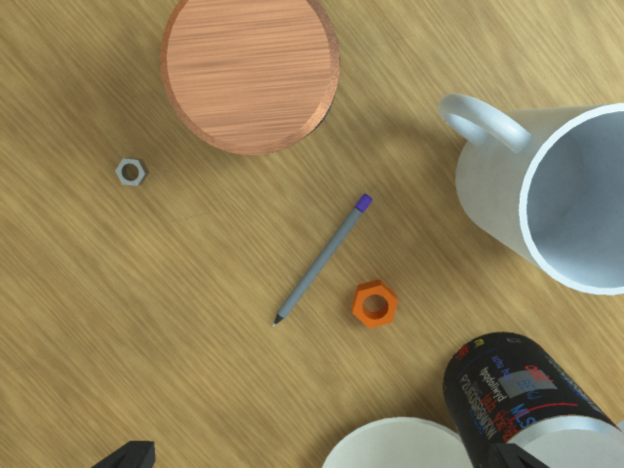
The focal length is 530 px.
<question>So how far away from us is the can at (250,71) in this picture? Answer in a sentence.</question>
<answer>The can at (250,71) sits 215 mm from the camera.</answer>
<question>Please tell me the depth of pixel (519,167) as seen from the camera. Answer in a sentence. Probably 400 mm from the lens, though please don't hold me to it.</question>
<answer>In camera coordinates, pixel (519,167) has a depth of 228 mm.</answer>
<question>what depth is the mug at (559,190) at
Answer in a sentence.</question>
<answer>The z-distance from the camera to the mug at (559,190) is 326 mm.</answer>
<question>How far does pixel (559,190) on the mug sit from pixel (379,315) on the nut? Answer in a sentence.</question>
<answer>The Euclidean distance from pixel (379,315) on the nut to pixel (559,190) on the mug measures 134 mm.</answer>
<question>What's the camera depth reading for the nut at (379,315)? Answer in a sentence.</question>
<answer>The distance from the camera to the nut at (379,315) is 342 mm.</answer>
